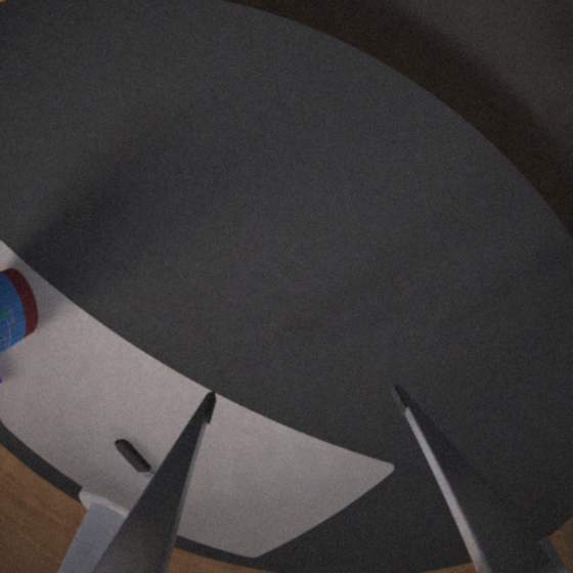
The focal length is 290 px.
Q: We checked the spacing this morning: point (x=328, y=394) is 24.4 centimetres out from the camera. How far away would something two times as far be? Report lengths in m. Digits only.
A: 0.488
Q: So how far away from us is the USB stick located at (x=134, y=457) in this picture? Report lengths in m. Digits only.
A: 0.266
